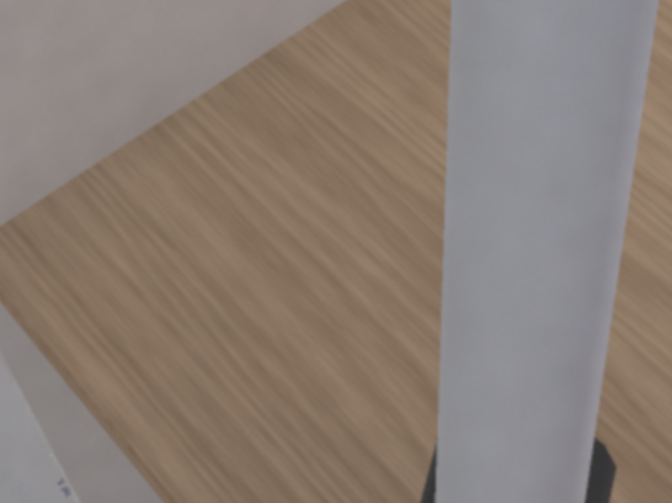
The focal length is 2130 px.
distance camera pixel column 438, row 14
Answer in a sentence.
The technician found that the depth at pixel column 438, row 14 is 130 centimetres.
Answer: Seen from the camera, pixel column 438, row 14 lies at a depth of 130 centimetres.
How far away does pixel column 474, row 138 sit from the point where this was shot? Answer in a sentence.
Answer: The camera is separated from pixel column 474, row 138 by 63.9 centimetres.
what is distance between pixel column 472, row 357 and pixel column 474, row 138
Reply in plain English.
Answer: Straight-line distance, pixel column 472, row 357 to pixel column 474, row 138: 11.6 centimetres.
